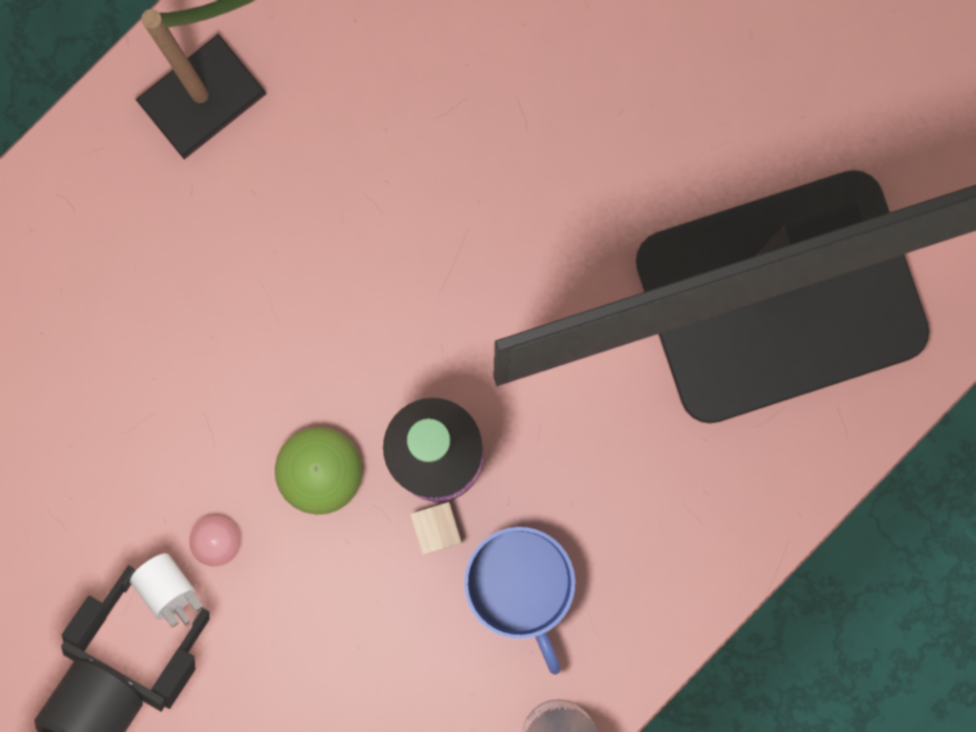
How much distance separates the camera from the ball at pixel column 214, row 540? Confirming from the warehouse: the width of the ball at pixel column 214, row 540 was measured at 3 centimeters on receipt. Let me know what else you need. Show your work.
Real size ≈ 3.0 cm (given)
Edge pixels: (197, 523), (233, 558)
Apparent size = √((233 − 197)² + (558 − 523)²) = 50 px
Focal length ≈ 2160 px
Depth = focal length × real size ÷ apparent size = 2160 × 3.0 ÷ 50 = 129.6 cm
